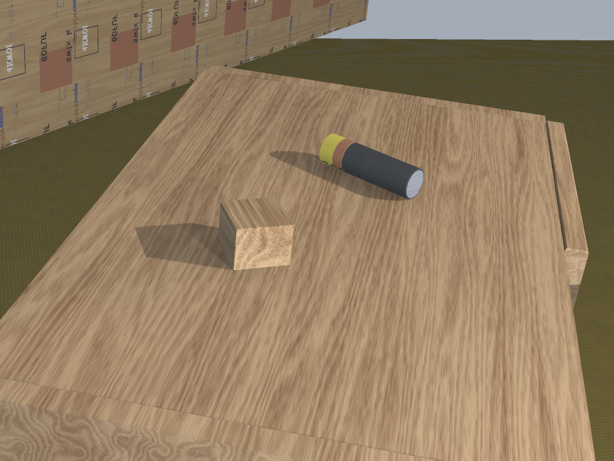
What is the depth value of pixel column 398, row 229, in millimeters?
578
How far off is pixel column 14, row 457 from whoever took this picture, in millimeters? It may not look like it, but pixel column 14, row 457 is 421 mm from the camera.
421
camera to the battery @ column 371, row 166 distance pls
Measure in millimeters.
617
